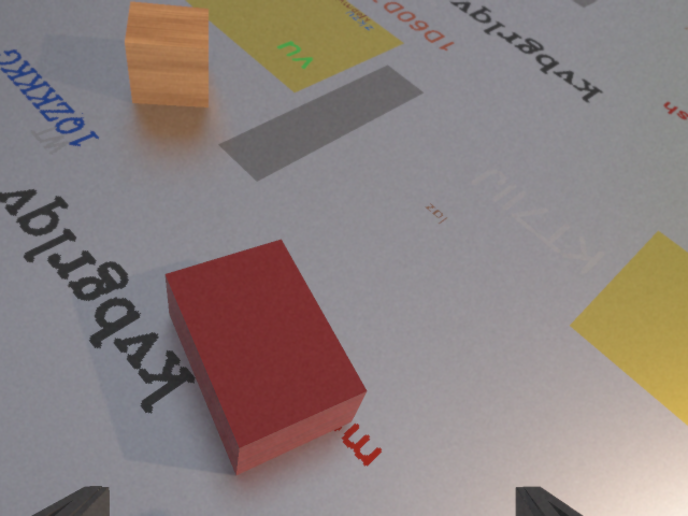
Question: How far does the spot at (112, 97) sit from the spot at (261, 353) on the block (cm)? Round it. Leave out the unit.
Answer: 18

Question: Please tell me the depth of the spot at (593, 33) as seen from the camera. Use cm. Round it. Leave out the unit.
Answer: 43

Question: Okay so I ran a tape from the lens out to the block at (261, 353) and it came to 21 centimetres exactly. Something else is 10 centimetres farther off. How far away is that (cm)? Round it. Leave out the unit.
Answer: 31

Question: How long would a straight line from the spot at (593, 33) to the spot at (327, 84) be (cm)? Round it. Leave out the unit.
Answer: 23

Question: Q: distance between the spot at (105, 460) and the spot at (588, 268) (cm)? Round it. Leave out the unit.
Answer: 24

